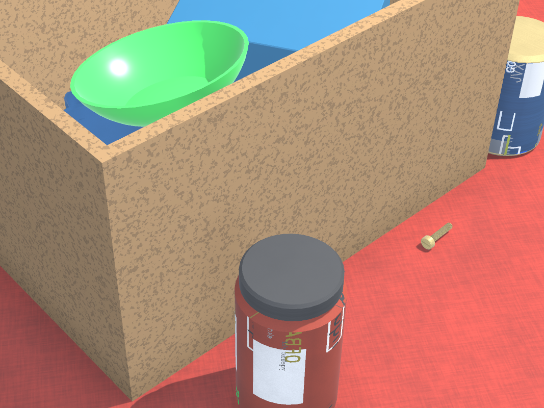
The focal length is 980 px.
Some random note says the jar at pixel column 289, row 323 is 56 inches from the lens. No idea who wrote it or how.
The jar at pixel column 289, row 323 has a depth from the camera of 24 inches.
